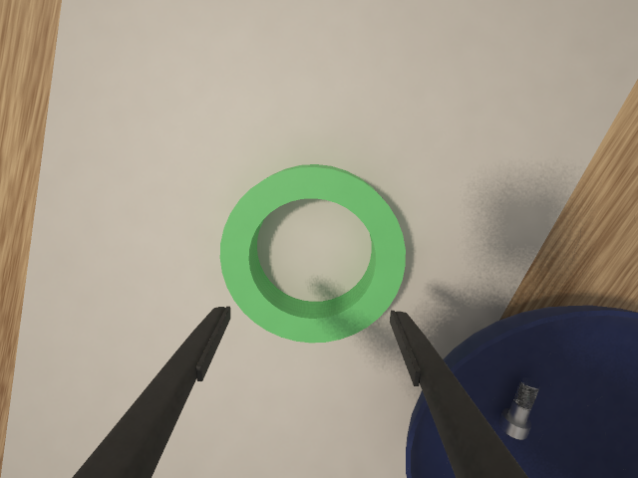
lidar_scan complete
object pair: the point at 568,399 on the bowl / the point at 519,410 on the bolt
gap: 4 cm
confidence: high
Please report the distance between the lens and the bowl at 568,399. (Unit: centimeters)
23 cm
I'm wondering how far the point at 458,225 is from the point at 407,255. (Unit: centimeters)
3 cm
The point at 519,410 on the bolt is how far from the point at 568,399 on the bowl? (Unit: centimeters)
4 cm
